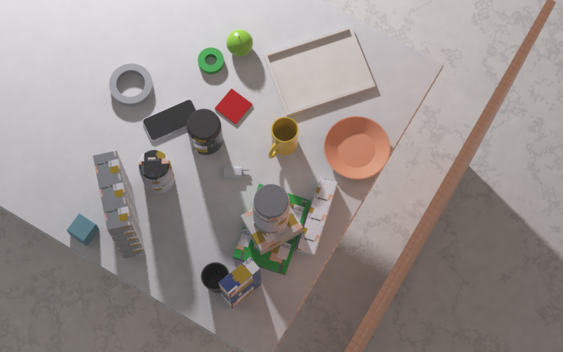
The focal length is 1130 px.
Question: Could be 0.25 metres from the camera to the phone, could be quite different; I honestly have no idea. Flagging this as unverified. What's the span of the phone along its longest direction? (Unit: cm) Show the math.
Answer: Depth ~ 296.4 cm
Opposite edges: (146, 131), (196, 109)
Span in pixels = sqrt((196 - 146)**2 + (131 - 109)**2) = 55 px
Real span = depth * span in pixels / focal length = 296.4 * 55 / 1130 = 14.4 cm
